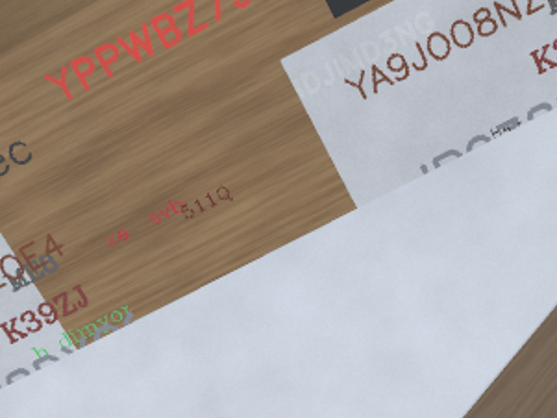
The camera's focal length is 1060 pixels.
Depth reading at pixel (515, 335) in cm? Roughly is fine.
38 centimetres
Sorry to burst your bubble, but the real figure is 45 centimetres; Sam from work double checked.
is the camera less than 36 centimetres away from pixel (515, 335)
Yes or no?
No
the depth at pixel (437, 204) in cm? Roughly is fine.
43 centimetres
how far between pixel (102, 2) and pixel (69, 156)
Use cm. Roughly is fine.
6 centimetres
